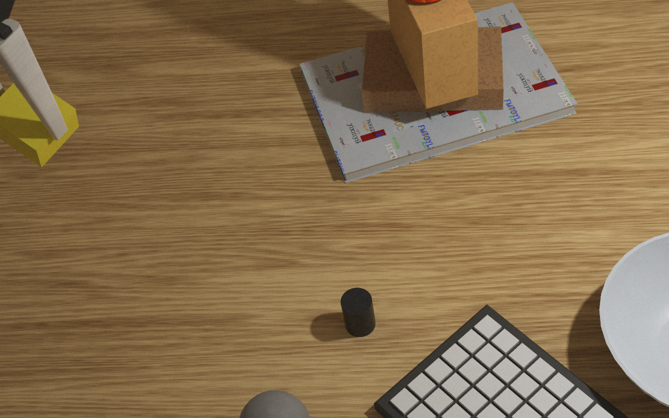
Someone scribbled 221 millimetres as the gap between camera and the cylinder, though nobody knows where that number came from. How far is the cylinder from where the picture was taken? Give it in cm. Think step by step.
Actual size ≈ 2.5 cm
Edges: (343, 314), (373, 309)
Size in the image = √((373 − 343)² + (314 − 309)²) = 30 px
Focal length ≈ 1000 px
Depth = focal length × actual size ÷ size in the image = 1000 × 2.5 ÷ 30 = 83.3 cm
